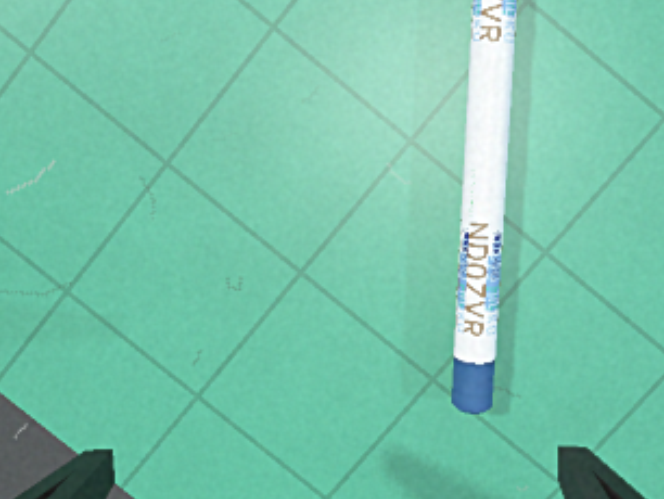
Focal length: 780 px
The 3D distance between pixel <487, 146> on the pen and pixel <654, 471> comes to 8.9 cm.
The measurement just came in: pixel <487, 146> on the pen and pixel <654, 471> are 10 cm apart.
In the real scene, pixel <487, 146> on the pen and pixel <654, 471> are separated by 10 cm, point to point.
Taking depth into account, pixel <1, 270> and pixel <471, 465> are 13.8 cm apart.
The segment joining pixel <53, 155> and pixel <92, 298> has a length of 4 cm.
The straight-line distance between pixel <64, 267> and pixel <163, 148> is 4.3 cm.
